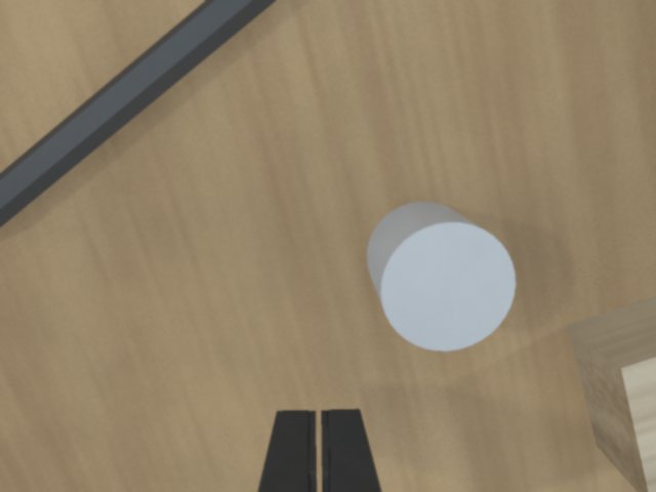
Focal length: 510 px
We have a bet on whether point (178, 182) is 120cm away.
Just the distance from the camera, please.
Around 11.4cm
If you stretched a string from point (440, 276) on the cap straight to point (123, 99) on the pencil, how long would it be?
Around 7.2cm
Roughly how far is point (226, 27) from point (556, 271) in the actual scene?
Around 9.3cm
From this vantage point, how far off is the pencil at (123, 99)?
Around 10.2cm
